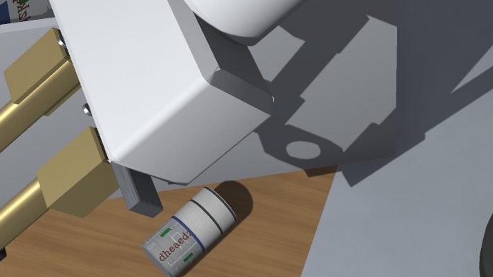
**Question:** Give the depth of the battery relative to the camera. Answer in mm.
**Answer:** 707 millimetres

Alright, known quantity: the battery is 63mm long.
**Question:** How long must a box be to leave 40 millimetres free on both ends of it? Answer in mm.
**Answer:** 143 millimetres

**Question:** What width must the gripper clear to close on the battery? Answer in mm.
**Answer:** 32 millimetres

